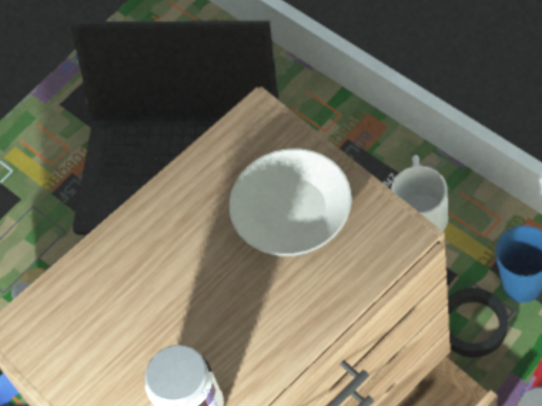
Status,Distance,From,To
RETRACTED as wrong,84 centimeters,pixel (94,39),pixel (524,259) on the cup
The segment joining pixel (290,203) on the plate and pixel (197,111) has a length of 59 centimeters.
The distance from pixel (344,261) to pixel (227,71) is 62 centimeters.
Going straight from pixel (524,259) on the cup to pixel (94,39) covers 75 centimeters.
